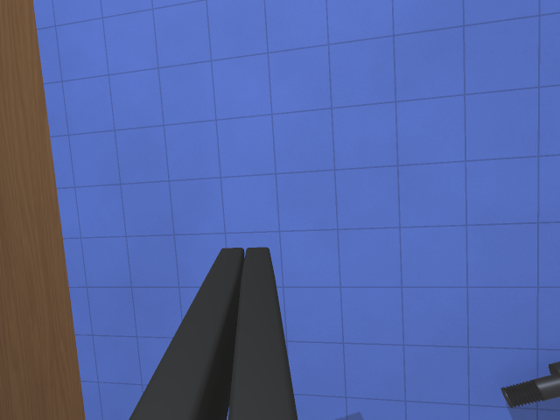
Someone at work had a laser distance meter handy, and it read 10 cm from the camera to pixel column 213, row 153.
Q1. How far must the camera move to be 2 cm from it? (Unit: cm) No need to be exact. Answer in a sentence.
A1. It works out to 8 cm.

